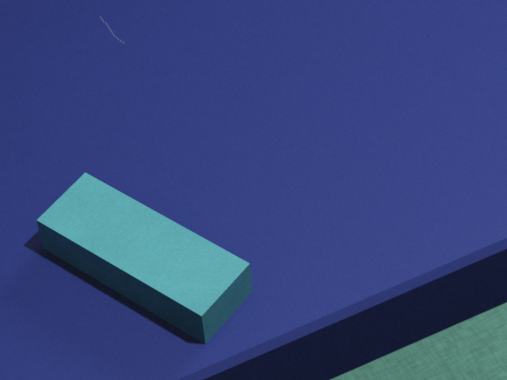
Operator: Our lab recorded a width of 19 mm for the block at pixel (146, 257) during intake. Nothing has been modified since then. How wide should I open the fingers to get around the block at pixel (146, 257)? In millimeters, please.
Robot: 19 mm wide.
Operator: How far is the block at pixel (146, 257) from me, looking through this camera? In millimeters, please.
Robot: 360 mm from the camera.
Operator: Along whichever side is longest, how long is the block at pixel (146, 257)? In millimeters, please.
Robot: It's 47 mm long.
